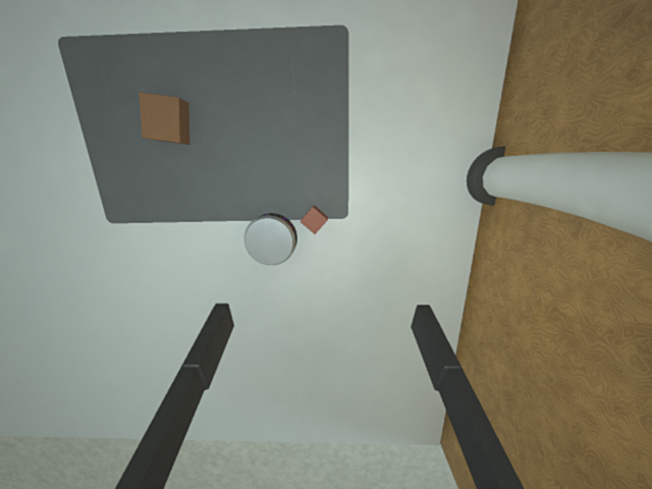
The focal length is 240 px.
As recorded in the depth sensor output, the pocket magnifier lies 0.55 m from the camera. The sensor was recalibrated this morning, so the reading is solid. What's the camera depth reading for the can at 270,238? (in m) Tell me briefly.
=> Its depth is about 0.392 m.
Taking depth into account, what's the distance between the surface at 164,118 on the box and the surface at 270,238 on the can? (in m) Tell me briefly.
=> It's about 0.23 m.
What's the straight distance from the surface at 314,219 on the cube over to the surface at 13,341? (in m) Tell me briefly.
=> 0.683 m
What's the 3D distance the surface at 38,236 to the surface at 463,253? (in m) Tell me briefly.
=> approx 0.762 m
